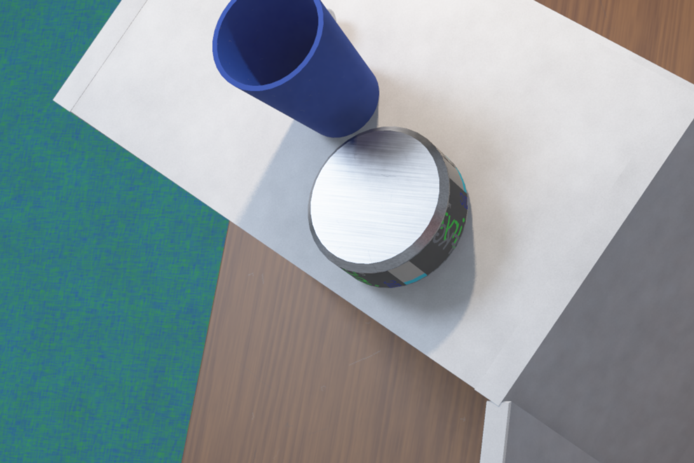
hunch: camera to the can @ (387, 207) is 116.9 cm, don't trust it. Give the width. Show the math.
Depth ≈ 98.9 cm
Edges: (325, 161), (451, 252)
Span in the image = √((451 - 325)² + (252 - 161)²) = 155 px
Focal length ≈ 1810 px
True span = depth × span in the image / focal length = 98.9 × 155 / 1810 = 8.5 cm
